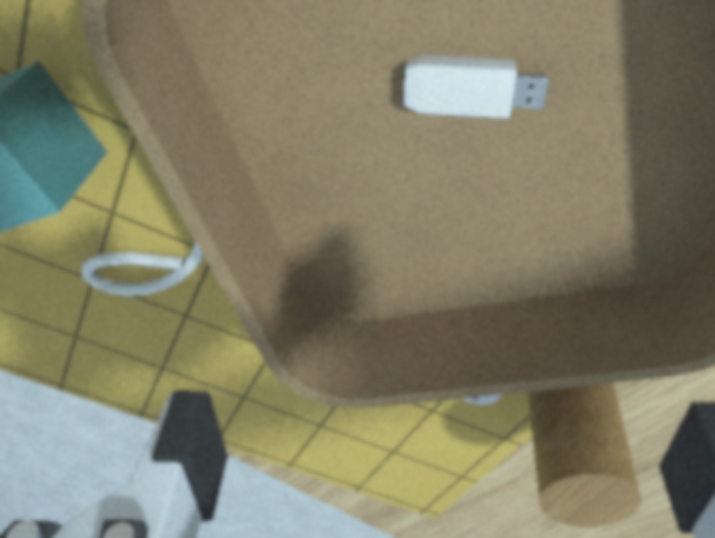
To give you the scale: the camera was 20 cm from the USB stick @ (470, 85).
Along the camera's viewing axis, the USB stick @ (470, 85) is 20 cm out.
